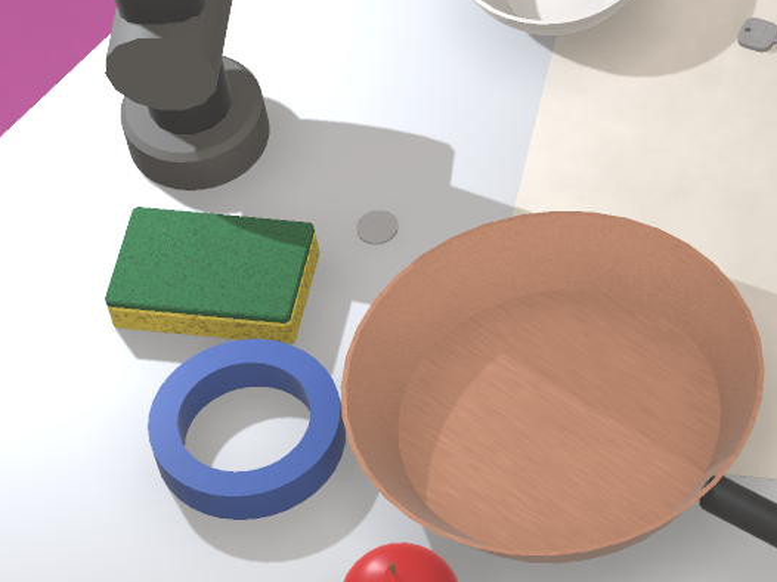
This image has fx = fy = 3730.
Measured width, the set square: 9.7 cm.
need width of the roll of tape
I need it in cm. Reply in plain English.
Probably around 11 cm.
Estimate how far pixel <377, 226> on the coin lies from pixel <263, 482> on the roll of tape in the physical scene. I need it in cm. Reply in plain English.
Estimated: 20 cm.
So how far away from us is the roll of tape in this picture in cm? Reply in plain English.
The depth is 210 cm.
